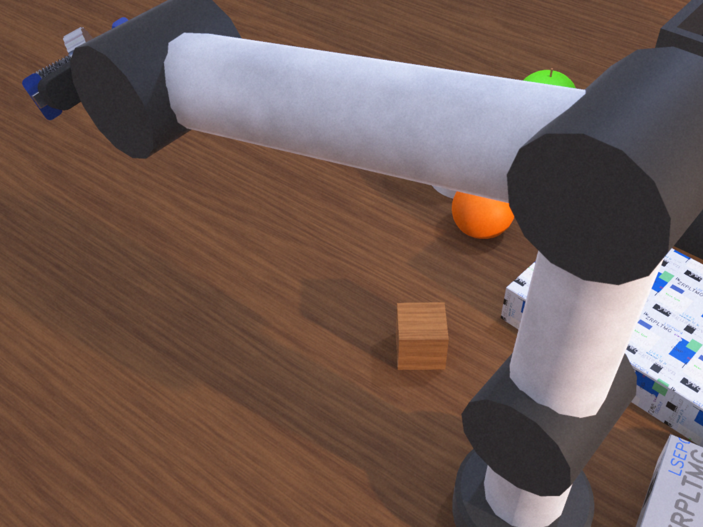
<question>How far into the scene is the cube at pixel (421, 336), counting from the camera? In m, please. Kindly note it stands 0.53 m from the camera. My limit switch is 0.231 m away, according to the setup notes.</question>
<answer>0.53 m</answer>
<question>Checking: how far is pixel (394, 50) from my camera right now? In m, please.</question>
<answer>0.83 m</answer>
